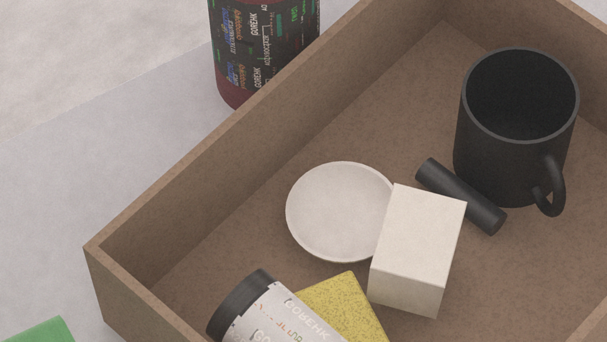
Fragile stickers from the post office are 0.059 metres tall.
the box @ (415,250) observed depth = 1.069 metres
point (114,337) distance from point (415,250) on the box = 0.246 metres
